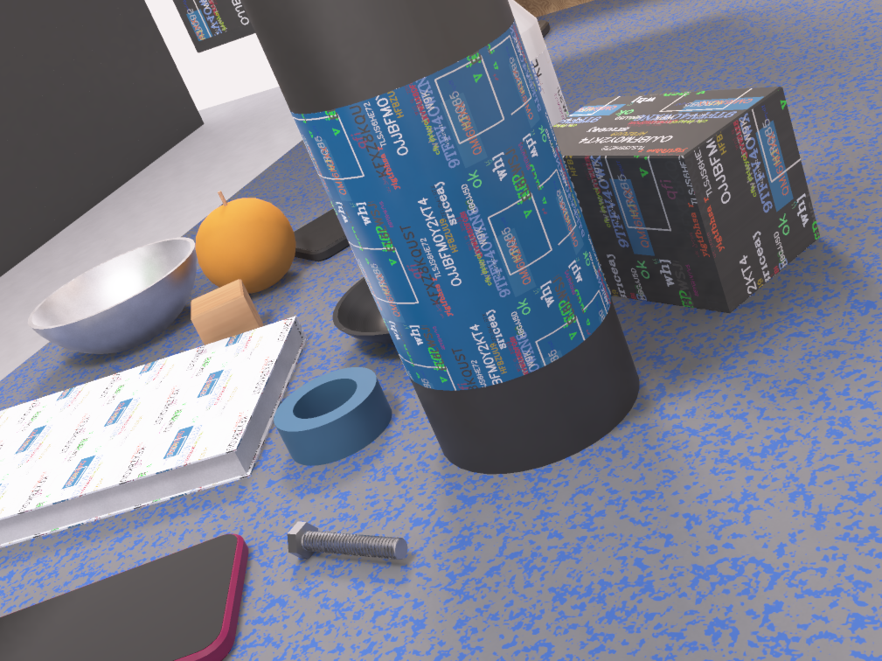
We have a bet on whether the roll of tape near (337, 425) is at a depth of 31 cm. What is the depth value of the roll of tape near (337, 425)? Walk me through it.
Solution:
Physical size ≈ 4.9 cm
Endpoints: (284, 441), (382, 391)
Size in pixels = √((382 − 284)² + (441 − 391)²) = 110 px
Focal length ≈ 1070 px
Distance from the camera = focal length × physical size ÷ size in pixels = 1070 × 4.9 ÷ 110 = 47.7 cm
